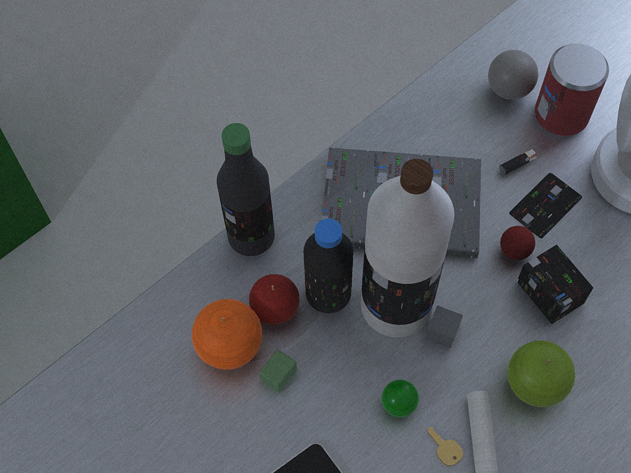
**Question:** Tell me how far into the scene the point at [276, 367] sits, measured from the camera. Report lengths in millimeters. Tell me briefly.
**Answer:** Somewhere near 1115 mm.

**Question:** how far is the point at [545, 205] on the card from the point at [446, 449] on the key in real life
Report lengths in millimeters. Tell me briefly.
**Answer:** I'd say 351 mm.

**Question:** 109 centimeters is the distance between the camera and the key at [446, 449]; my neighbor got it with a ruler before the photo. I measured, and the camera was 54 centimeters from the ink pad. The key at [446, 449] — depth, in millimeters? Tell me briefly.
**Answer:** 1090 mm, as you mentioned.

